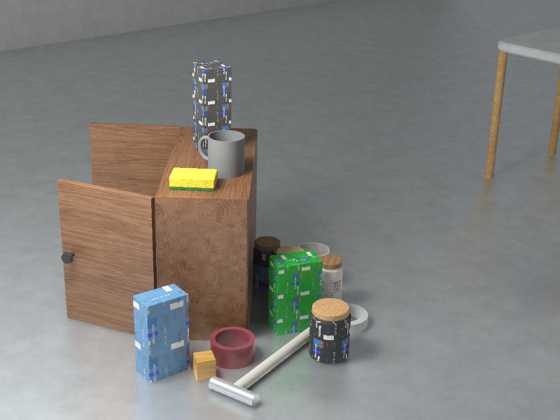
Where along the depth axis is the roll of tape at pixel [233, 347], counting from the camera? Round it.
200cm
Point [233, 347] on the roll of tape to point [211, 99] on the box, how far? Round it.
59cm
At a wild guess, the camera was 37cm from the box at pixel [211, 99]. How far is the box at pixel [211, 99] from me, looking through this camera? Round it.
219cm
